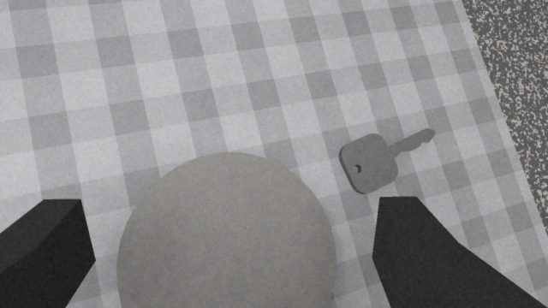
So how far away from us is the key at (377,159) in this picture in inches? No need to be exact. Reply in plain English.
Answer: Around 7 inches.
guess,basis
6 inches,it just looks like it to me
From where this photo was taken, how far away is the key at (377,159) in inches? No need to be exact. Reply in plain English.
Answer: Approximately 7 inches.
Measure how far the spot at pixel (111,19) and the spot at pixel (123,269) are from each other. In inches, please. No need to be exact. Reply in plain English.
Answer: roughly 4 inches
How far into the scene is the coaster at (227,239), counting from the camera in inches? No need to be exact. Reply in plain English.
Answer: It's 6 inches away.
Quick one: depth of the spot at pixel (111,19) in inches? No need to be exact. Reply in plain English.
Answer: About 6 inches.
